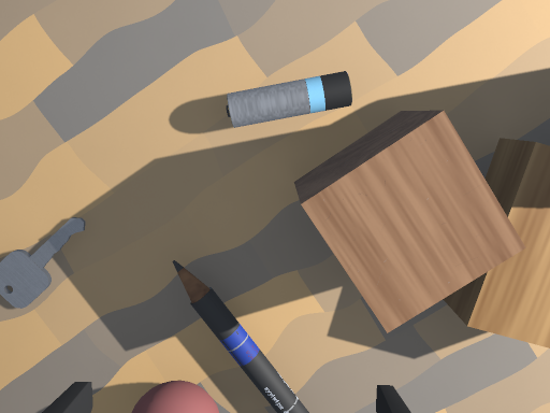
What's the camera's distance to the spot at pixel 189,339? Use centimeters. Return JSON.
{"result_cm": 23.5}
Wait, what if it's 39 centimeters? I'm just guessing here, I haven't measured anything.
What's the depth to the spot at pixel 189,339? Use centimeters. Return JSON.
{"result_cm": 23.5}
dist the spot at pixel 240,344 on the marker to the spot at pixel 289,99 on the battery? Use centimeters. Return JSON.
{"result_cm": 10.9}
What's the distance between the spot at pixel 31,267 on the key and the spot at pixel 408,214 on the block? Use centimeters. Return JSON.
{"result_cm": 16.6}
